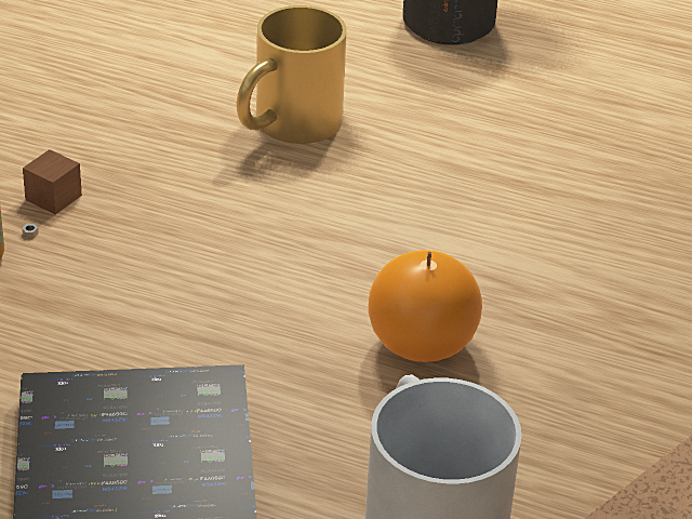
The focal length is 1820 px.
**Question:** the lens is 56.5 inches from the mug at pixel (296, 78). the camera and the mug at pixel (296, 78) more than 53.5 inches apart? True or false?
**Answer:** True

